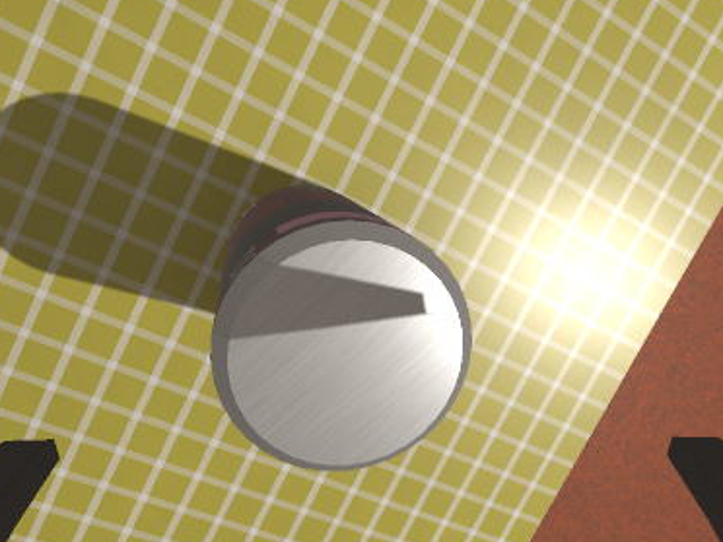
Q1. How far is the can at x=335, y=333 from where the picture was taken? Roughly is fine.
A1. approximately 14 cm

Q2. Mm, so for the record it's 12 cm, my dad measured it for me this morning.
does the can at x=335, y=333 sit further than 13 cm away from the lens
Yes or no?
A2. no

